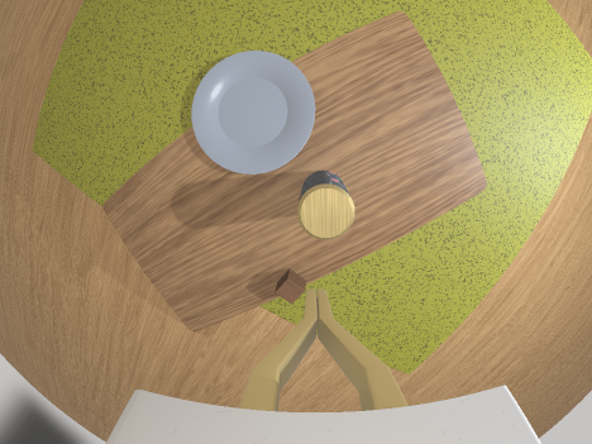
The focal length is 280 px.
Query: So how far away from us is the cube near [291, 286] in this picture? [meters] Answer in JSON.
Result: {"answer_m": 0.441}
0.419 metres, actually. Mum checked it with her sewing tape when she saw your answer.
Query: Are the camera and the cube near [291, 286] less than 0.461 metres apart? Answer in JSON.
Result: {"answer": true}
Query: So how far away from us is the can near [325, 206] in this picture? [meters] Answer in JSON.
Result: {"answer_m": 0.293}
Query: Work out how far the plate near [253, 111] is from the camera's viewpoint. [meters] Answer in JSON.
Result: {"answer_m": 0.372}
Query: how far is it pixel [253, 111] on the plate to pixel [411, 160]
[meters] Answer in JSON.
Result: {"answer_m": 0.239}
